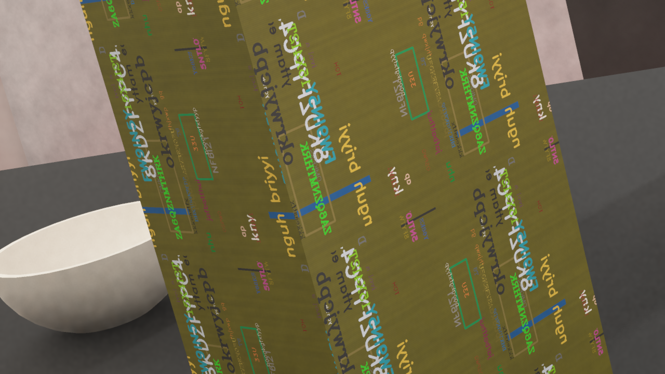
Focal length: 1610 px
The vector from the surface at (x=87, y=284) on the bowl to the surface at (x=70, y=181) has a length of 14 inches.
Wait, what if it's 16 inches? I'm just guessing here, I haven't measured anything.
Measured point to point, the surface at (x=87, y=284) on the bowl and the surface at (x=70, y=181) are 14 inches apart.
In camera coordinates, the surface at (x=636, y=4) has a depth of 65.9 inches.
